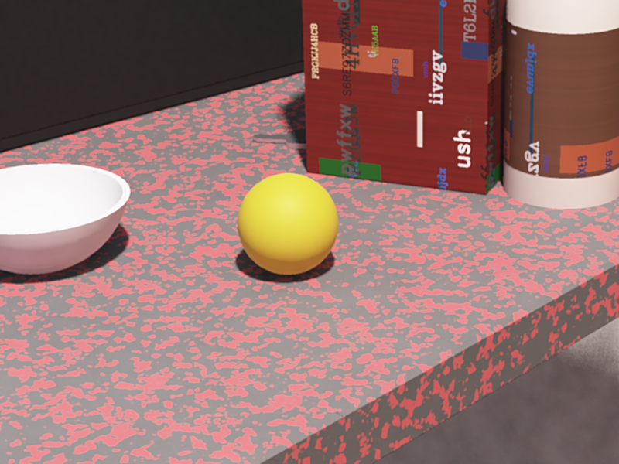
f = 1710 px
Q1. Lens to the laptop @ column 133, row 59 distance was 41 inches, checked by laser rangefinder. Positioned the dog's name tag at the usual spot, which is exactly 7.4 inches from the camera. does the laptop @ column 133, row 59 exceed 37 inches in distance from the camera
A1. Yes.

